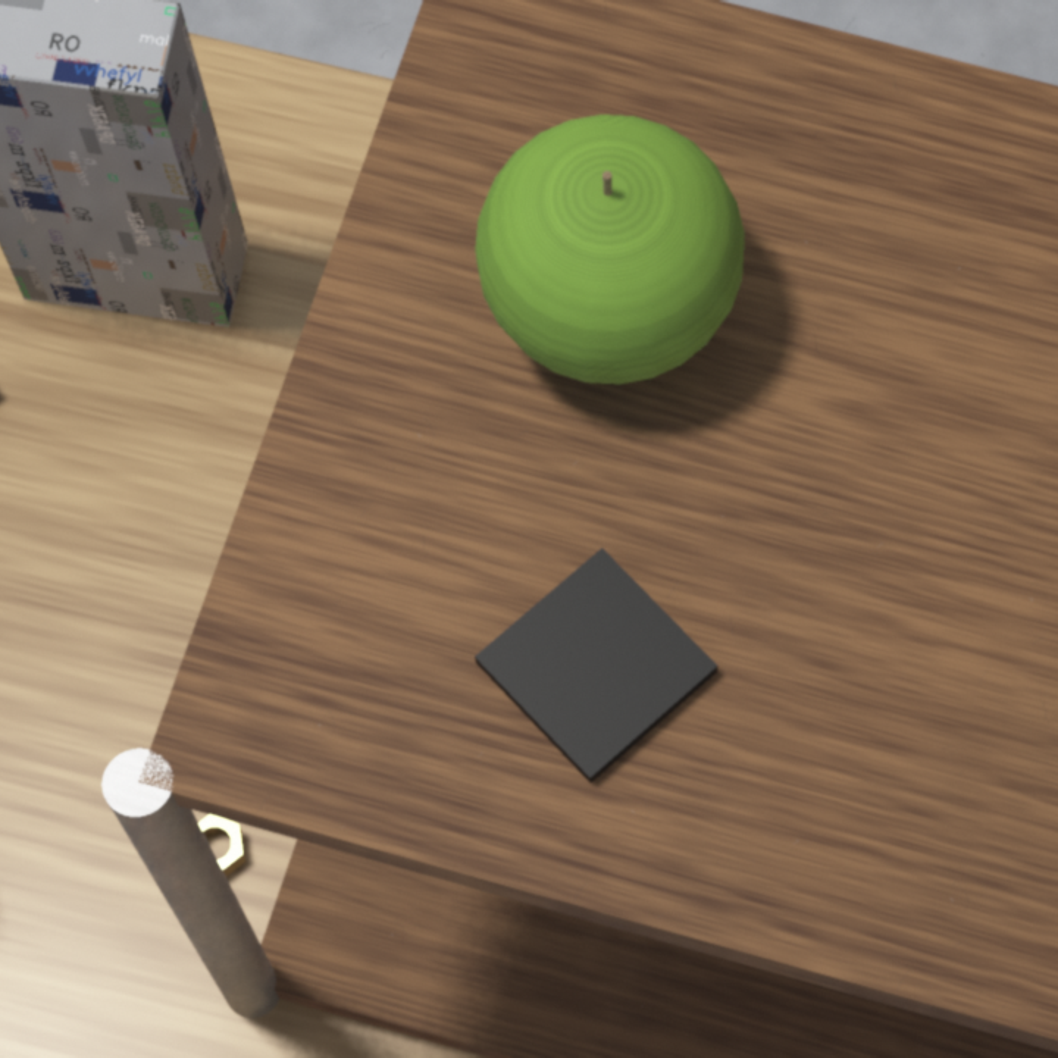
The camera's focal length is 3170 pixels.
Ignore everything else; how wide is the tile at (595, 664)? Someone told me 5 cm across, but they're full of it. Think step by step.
Distance ~ 89.5 cm
Opposite edges: (532, 722), (659, 606)
Size in the image = sqrt((659 - 532)**2 + (722 - 606)**2) = 172 px
Actual size = distance * size in the image / focal length = 89.5 * 172 / 3170 = 4.9 cm
